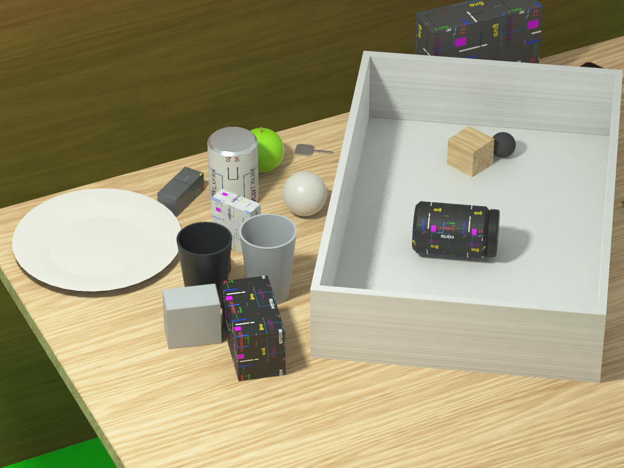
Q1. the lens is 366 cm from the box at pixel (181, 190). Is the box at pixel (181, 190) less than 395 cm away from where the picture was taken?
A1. yes

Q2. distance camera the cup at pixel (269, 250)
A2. approximately 342 cm

